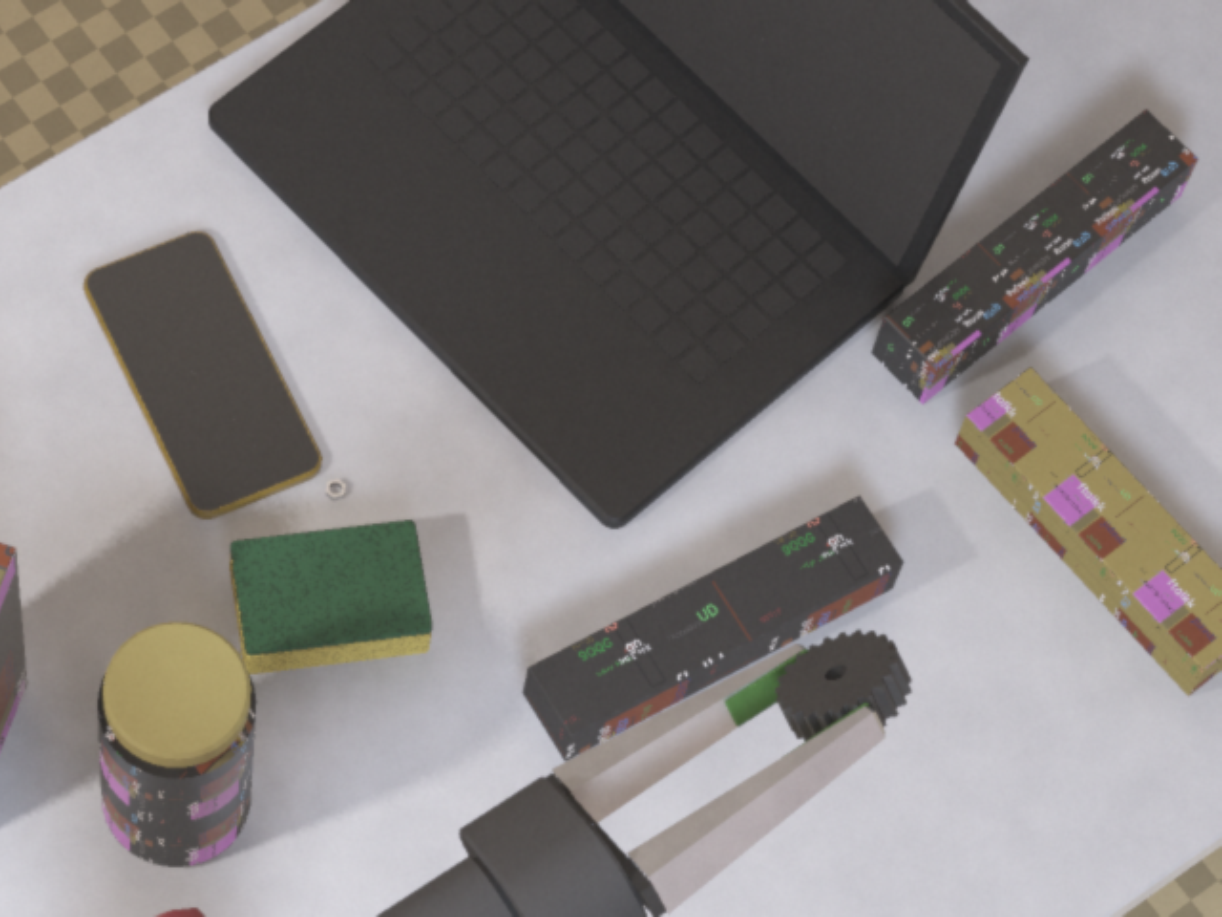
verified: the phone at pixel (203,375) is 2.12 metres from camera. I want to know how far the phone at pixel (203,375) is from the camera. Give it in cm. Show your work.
Depth = 212.0 cm (your figure)
There's nothing to calculate: the depth is 212.0 cm.
